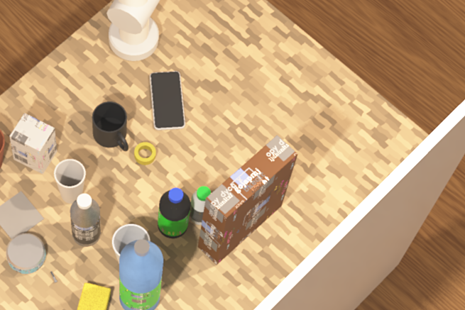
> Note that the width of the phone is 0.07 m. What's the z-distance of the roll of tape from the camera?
2.9 m.
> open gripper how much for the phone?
0.07 m.
